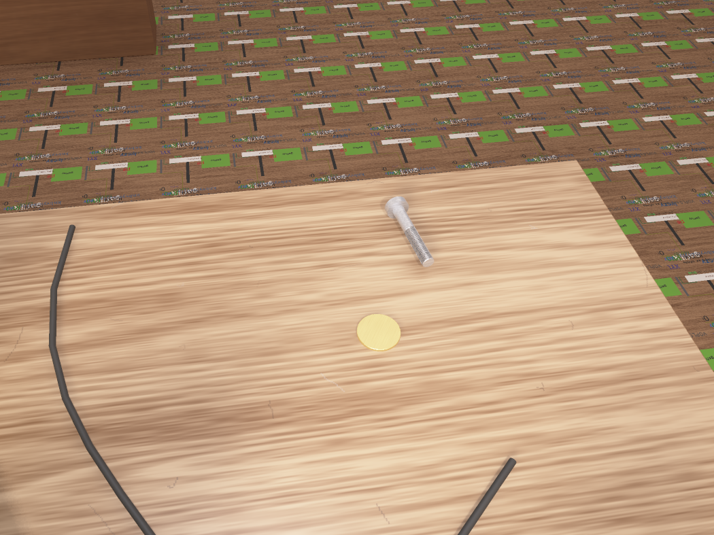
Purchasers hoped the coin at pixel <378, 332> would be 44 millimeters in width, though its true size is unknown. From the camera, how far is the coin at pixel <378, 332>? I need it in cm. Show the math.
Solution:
True size ≈ 2.4 cm
Edges: (357, 332), (400, 332)
Apparent size = 400 - 357 = 43 px
Focal length ≈ 650 px
Distance from the camera = focal length * true size / apparent size = 650 * 2.4 / 43 = 36.3 cm
